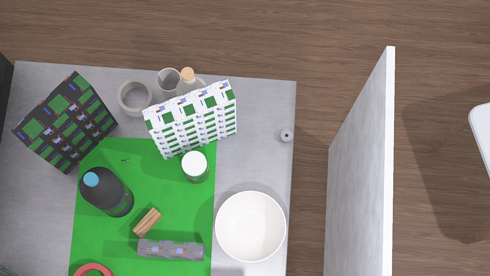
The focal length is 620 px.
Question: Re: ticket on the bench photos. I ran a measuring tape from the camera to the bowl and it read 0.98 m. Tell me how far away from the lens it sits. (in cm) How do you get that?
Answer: Depth = 98.0 cm (your figure)
There's nothing to calculate: the depth is 98.0 cm.
